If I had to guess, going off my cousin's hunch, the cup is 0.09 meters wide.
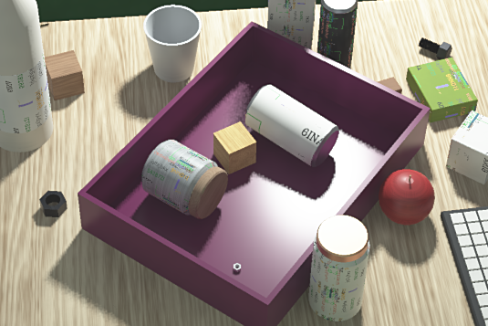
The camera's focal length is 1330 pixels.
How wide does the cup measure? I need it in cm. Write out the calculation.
Depth ≈ 192.2 cm
Edge pixels: (148, 43), (198, 43)
Apparent span = 198 - 148 = 50 px
Real span = depth · apparent span / focal length = 192.2 · 50 / 1330 = 7.2 cm
